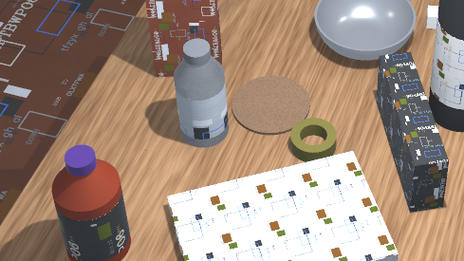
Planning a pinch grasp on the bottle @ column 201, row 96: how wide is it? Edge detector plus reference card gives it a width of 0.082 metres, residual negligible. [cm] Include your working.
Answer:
True size = 8.2 cm (from the question)
Answer: 8.2 cm
